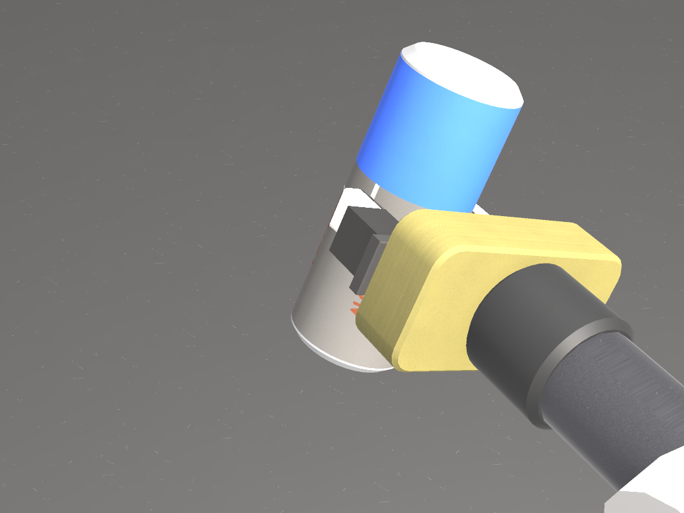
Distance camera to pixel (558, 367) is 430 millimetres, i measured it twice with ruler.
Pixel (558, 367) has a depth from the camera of 430 millimetres.
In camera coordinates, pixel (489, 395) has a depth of 1644 millimetres.
